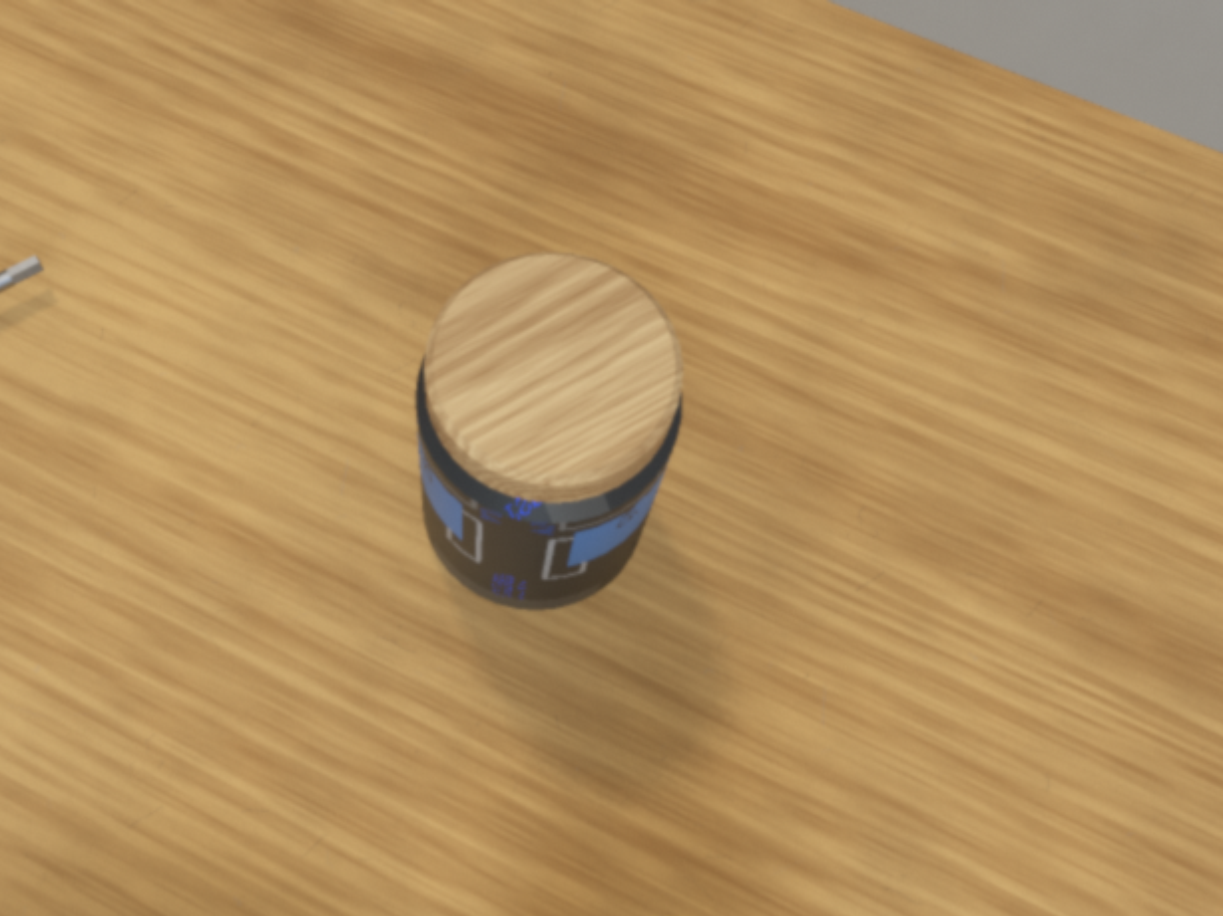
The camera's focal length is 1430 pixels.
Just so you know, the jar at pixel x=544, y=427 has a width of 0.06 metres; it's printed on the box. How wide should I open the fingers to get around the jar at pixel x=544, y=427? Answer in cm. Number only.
6

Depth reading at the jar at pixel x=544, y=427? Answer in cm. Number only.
31.4

